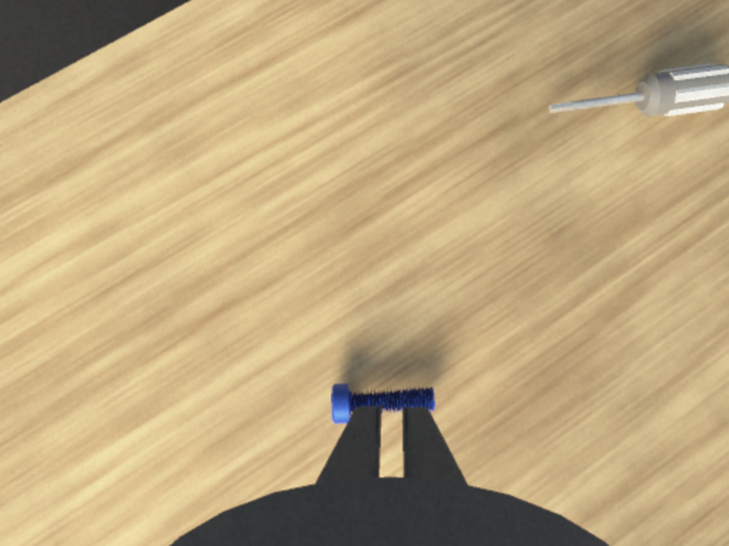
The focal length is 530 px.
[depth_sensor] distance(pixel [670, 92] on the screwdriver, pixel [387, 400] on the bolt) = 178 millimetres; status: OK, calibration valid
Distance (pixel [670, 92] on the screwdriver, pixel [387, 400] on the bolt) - 178 millimetres
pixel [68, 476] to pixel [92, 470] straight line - 9 millimetres
